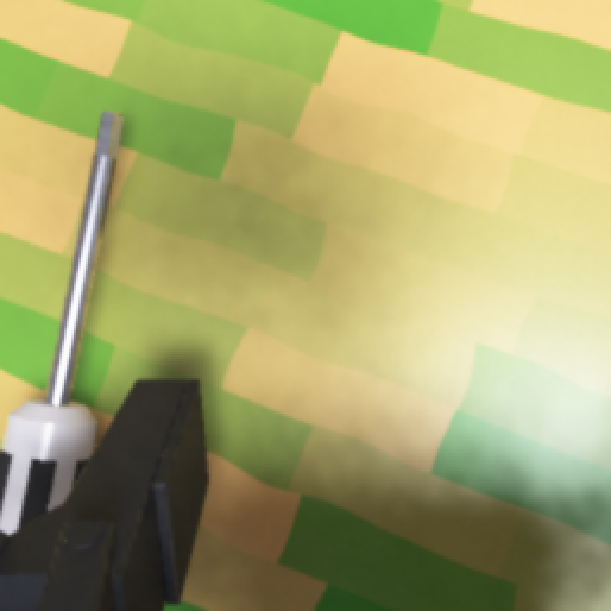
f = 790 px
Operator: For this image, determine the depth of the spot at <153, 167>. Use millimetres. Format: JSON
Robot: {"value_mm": 181}
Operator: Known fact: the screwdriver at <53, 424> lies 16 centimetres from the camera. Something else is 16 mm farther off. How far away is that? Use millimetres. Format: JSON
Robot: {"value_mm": 176}
